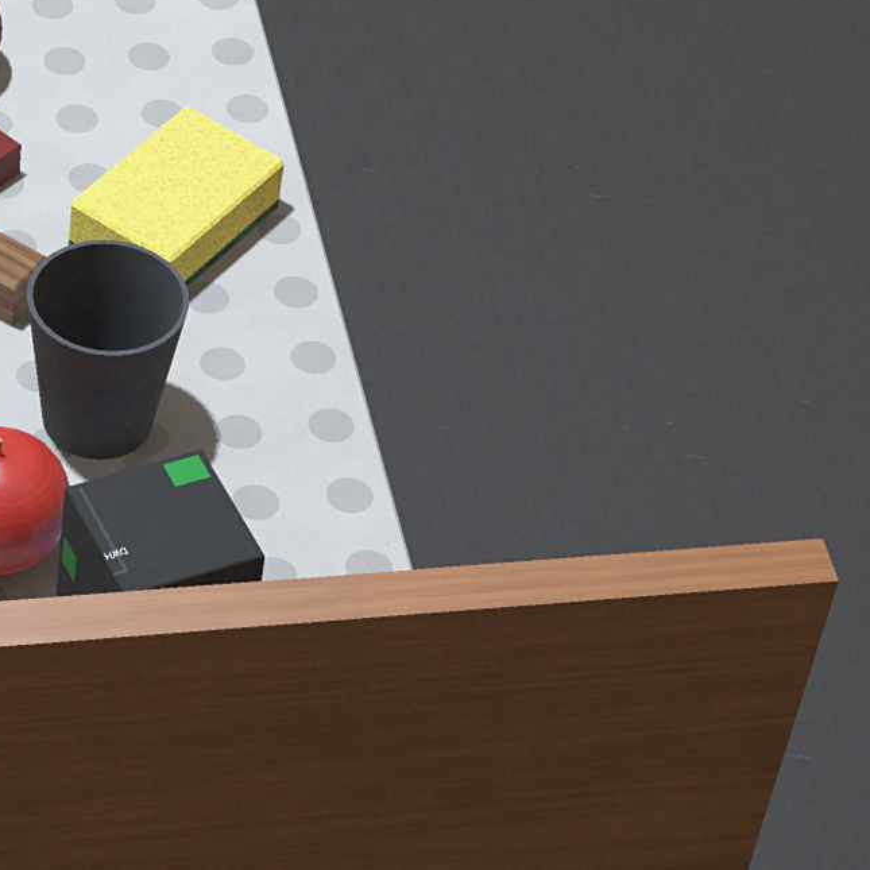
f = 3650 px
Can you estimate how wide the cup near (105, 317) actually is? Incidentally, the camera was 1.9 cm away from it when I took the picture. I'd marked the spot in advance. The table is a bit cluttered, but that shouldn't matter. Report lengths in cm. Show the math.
1.9 cm can't be right, so I'll go by the picture.
Distance ≈ 189.7 cm
Edge pixels: (34, 350), (174, 350)
Size in pixels = 174 - 34 = 140 px
Actual size = distance × size in pixels / focal length = 189.7 × 140 / 3650 = 7.3 cm
